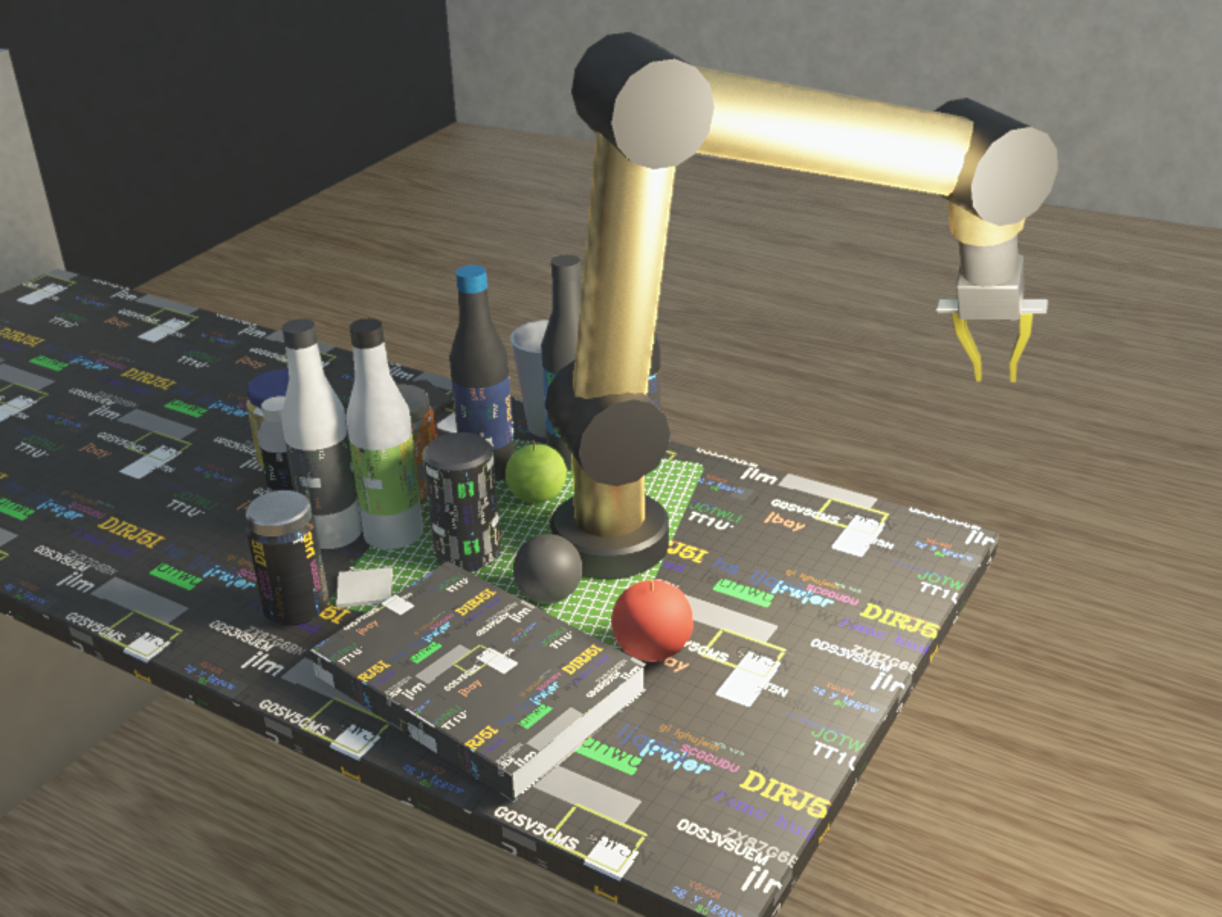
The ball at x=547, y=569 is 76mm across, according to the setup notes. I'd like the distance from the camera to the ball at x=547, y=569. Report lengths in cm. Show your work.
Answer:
Real size ≈ 7.6 cm, as given
Edge pixels: (514, 569), (581, 569)
Size in the image = 581 - 514 = 67 px
Focal length ≈ 1330 px
Distance = focal length * real size / size in the image = 1330 * 7.6 / 67 = 150.9 cm
